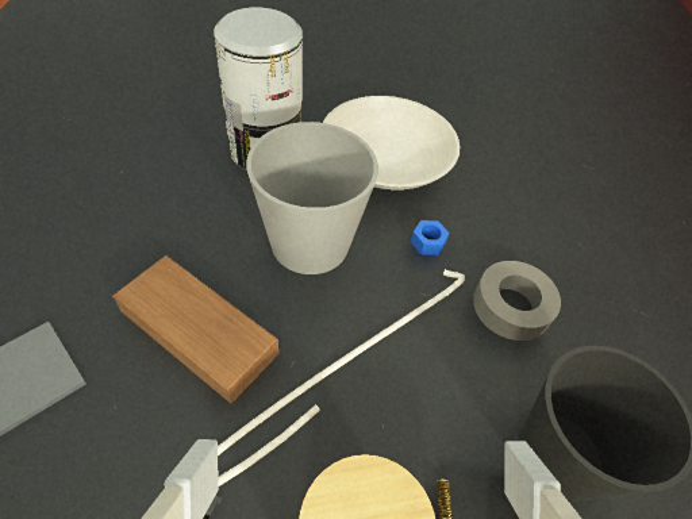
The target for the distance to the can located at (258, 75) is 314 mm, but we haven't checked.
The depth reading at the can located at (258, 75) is 373 mm.
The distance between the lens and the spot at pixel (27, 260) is 379 mm.
